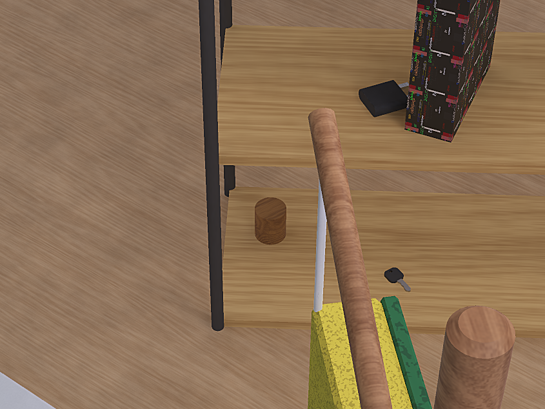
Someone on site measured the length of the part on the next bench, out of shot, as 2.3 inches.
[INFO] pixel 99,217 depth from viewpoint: 73.1 inches
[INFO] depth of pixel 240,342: 66.7 inches
